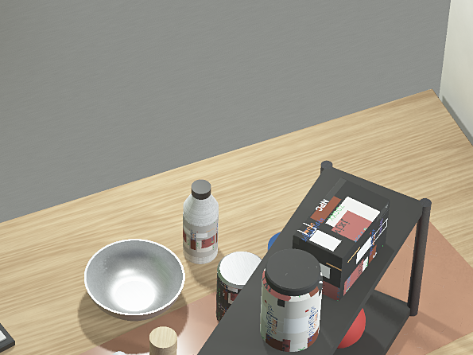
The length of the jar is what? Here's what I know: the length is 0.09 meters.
0.09 meters
